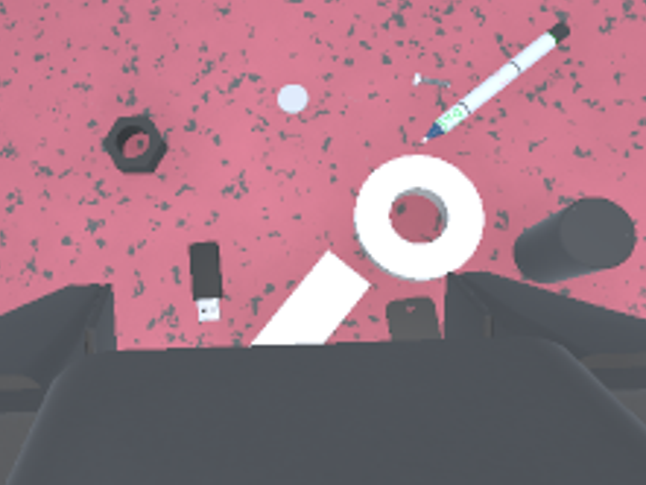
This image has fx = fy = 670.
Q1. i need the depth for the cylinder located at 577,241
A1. Measured from the camera, the cylinder located at 577,241 is 31.8 cm away.

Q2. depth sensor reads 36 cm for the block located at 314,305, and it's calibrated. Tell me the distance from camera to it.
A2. The block located at 314,305 sits 36 cm from the camera.

